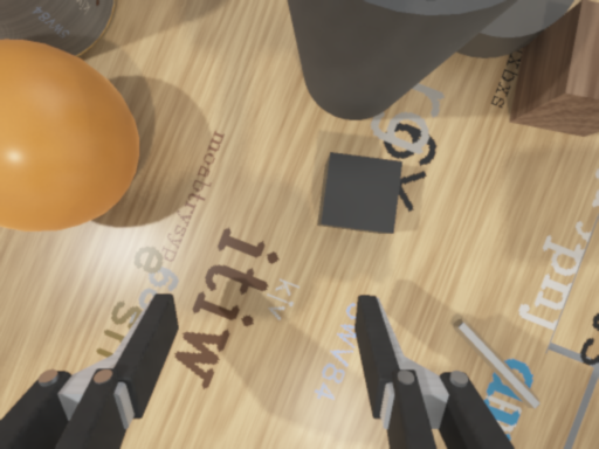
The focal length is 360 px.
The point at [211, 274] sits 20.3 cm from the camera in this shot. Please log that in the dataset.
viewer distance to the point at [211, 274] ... 20.3 cm.
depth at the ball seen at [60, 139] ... 13.4 cm.
